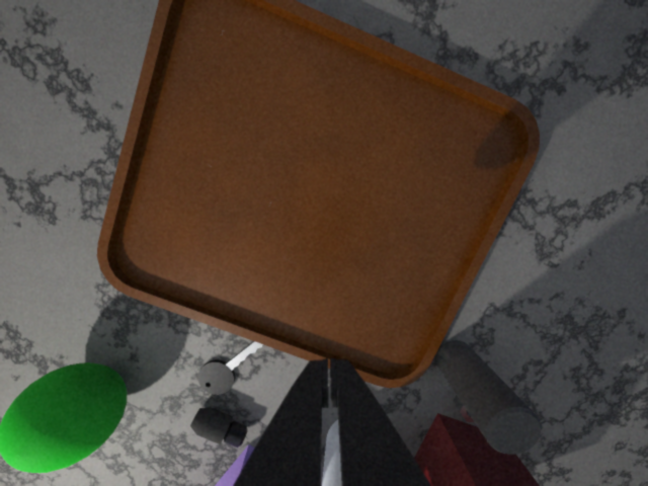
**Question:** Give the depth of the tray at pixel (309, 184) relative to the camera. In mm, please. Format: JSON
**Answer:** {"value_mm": 164}

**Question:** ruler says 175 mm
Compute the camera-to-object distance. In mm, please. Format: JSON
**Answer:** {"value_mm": 175}

